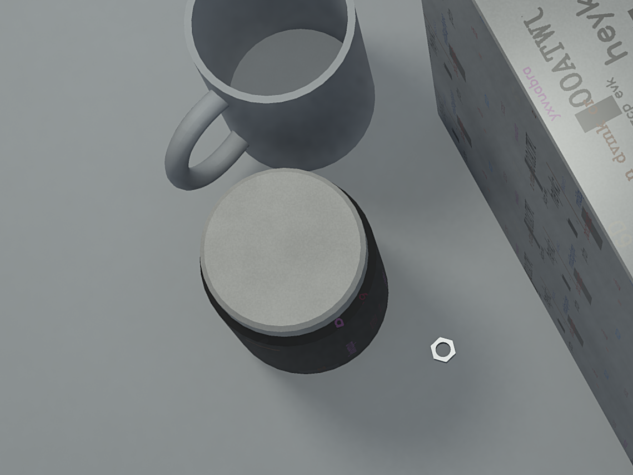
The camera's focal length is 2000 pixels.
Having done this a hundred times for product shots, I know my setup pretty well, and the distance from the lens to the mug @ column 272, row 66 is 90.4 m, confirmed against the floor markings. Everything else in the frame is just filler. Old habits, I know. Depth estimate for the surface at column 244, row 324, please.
Its depth is about 78.7 centimeters.
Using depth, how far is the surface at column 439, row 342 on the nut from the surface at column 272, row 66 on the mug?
Around 14.7 centimeters.
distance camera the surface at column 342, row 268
It's about 78.1 centimeters away.
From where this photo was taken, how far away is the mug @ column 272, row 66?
It looks closer to 90.4 centimeters, so I'd double-check that 90.4 m.
